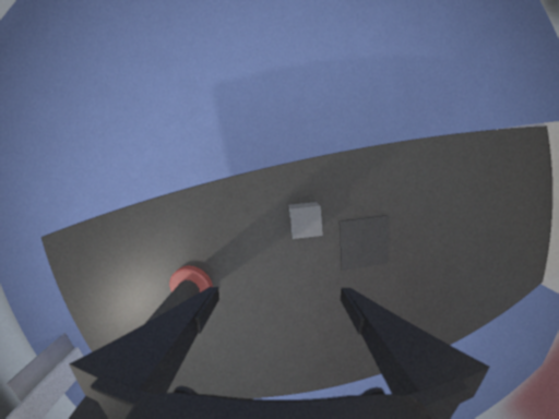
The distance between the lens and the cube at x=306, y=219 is 14.5 inches.
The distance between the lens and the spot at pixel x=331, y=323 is 17.9 inches.
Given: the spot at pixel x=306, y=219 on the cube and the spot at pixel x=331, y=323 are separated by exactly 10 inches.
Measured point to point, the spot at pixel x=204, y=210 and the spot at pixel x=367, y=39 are 57.5 inches apart.
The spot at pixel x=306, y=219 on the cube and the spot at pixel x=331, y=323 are 10 inches apart.
